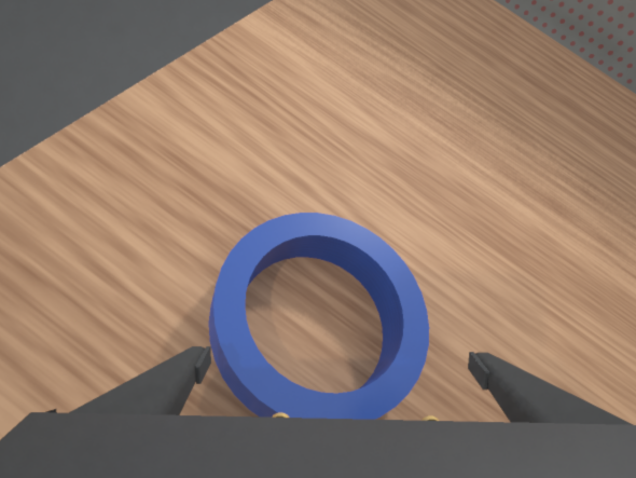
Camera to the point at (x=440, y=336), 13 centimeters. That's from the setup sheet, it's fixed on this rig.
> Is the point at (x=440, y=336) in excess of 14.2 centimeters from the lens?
No.
